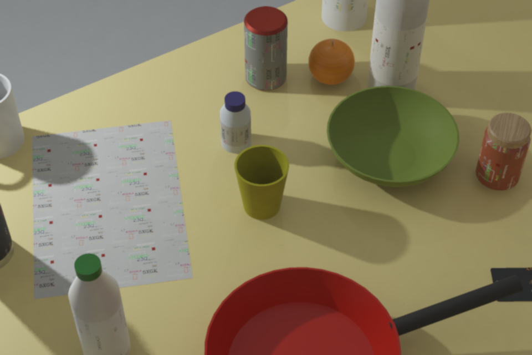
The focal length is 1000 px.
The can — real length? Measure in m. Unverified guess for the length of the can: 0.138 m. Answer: 0.132
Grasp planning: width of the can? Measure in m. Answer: 0.064
